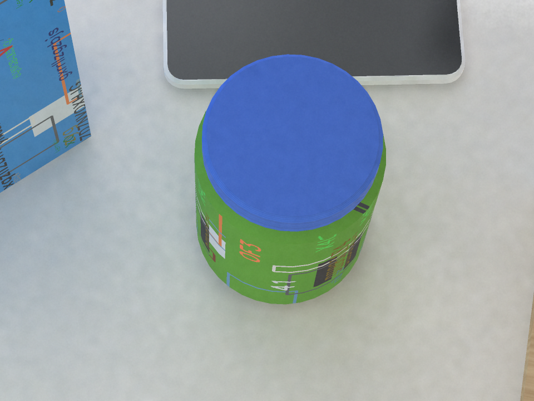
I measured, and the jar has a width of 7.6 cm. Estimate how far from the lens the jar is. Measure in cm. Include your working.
True size = 7.6 cm (your figure)
Edges: (195, 179), (382, 179)
Size in pixels = 382 - 195 = 187 px
Focal length ~ 1490 px
Distance from the camera = focal length * true size / size in pixels = 1490 * 7.6 / 187 = 60.6 cm
